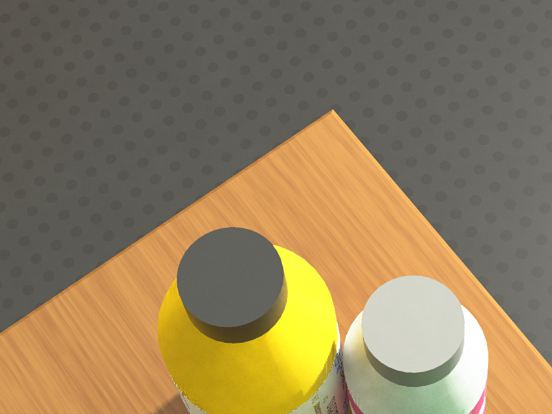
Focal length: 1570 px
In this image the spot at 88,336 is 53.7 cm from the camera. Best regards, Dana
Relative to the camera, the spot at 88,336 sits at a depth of 53.7 cm.
